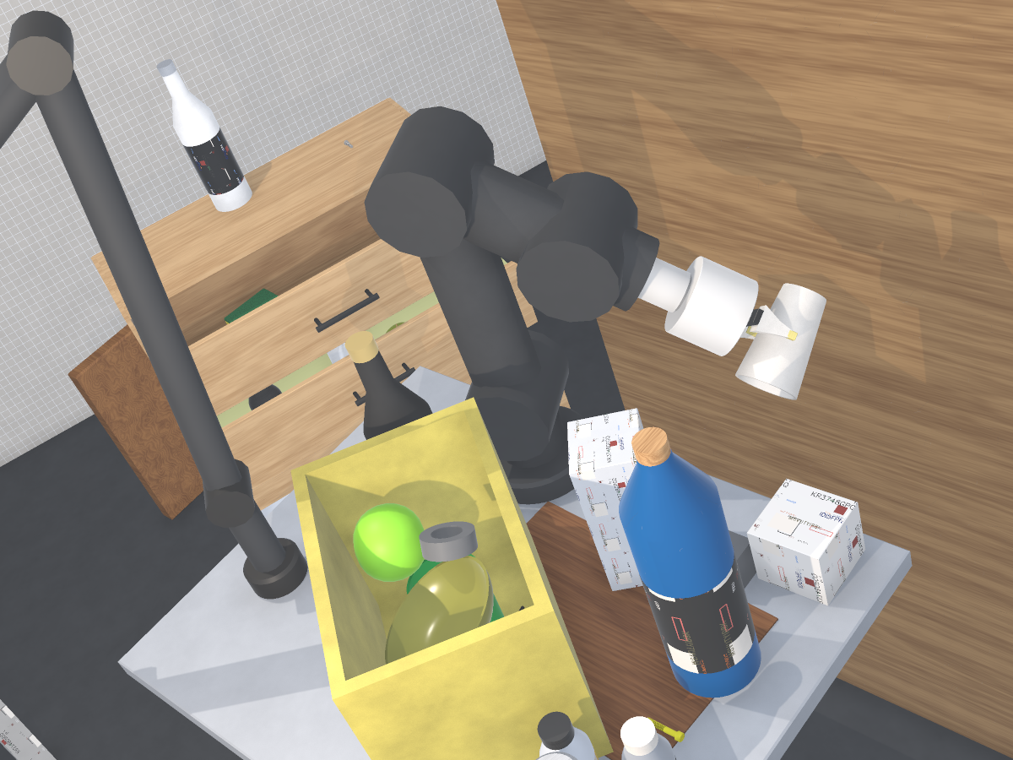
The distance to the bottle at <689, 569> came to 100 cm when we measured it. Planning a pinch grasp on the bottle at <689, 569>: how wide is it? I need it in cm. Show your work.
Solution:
Distance ≈ 100.0 cm, as given
Edge pixels: (640, 577), (732, 546)
Apparent span = sqrt((732 - 640)^2 + (577 - 546)^2) = 97 px
Focal length ≈ 1310 px
True span = distance * apparent span / focal length = 100.0 * 97 / 1310 = 7.4 cm
